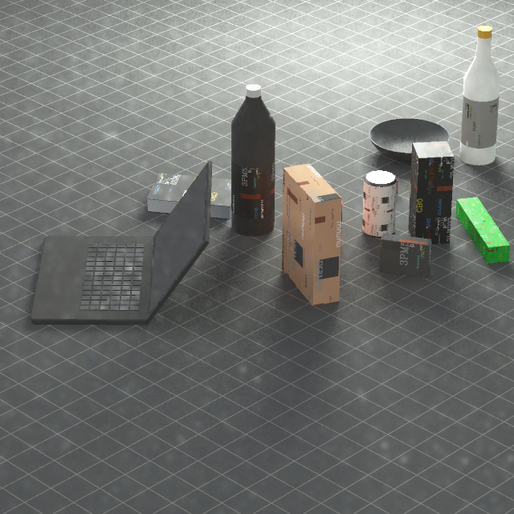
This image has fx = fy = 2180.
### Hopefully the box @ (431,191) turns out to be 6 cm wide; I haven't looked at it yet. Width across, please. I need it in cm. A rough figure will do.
8 cm.

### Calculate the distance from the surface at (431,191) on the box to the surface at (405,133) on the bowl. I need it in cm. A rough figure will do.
49 cm.

